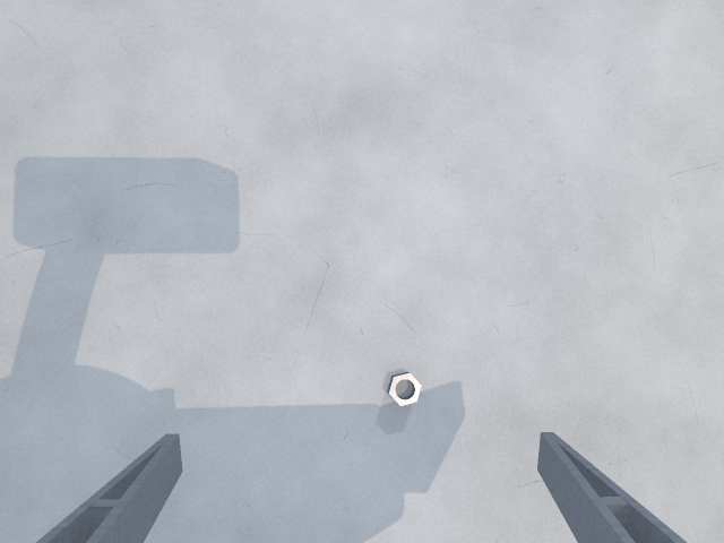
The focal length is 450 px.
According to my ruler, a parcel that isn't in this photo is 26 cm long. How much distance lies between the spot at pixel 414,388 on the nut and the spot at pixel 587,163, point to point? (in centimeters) 10.5 centimeters
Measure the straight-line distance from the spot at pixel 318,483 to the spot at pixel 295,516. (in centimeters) 1.2 centimeters
